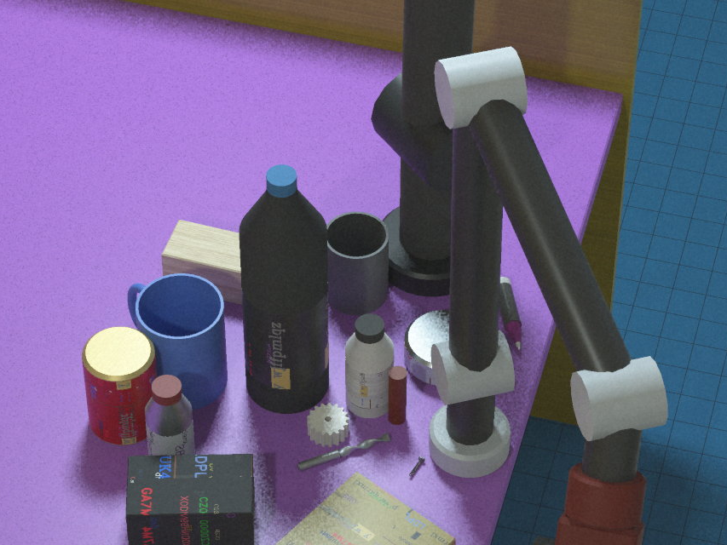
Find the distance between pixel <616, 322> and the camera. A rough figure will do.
3.8 m
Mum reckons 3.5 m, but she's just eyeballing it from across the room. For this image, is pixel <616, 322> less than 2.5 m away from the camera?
no
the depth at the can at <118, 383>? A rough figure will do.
2.8 m
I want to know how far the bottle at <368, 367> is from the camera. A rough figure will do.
2.8 m
